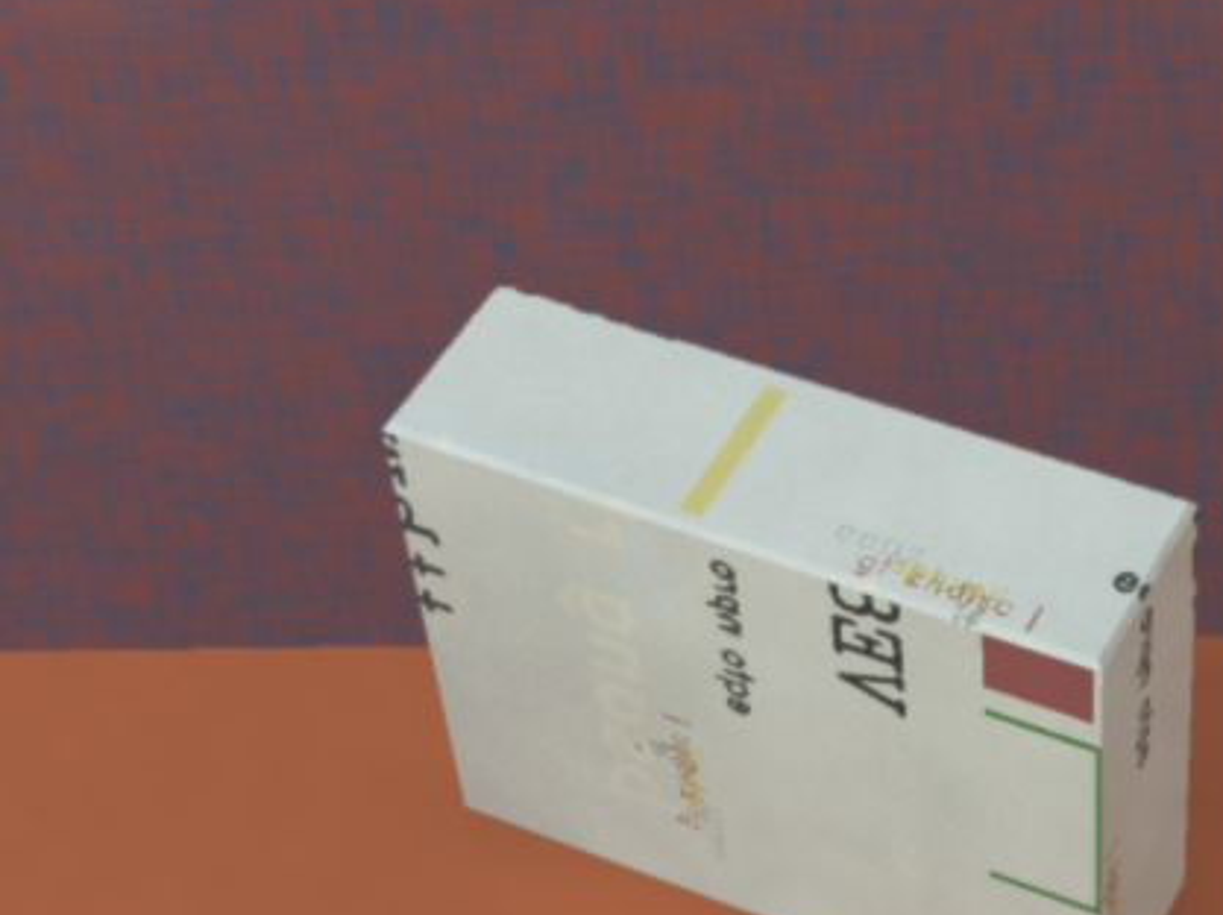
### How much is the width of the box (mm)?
94 millimeters

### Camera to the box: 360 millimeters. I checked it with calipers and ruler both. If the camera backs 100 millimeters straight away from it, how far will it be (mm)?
460 millimeters

